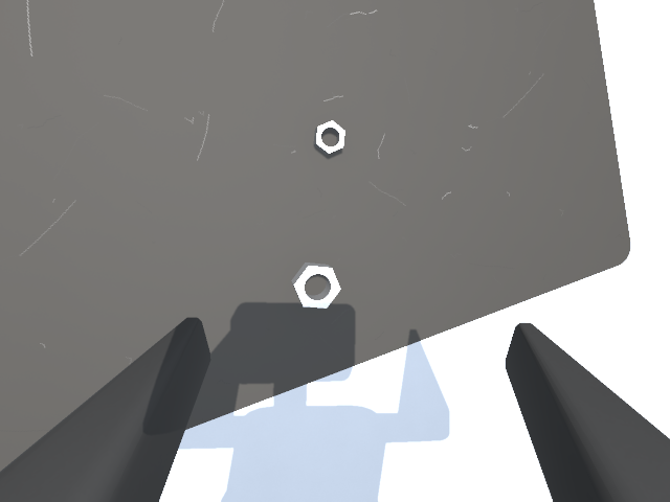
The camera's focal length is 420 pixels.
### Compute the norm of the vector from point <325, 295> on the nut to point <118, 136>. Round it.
approximately 4 inches

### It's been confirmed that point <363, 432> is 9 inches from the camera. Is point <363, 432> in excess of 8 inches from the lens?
yes

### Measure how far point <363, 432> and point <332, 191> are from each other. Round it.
approximately 5 inches

